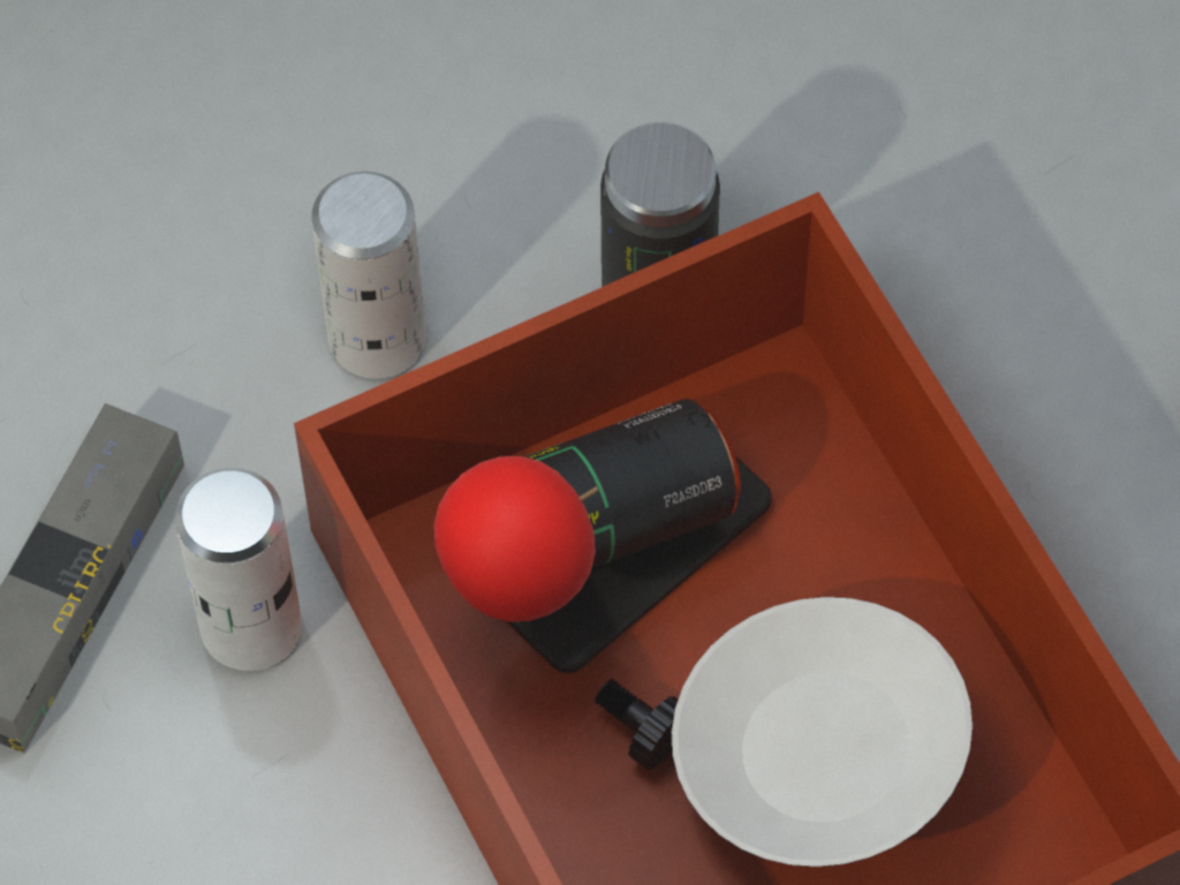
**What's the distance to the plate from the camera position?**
Roughly 1.94 meters.

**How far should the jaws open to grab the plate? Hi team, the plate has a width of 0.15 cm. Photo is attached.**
It looks closer to 0.15 meters, so I'd double-check that 0.15 cm.

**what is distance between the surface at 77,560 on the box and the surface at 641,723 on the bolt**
About 0.3 meters, straight-line.

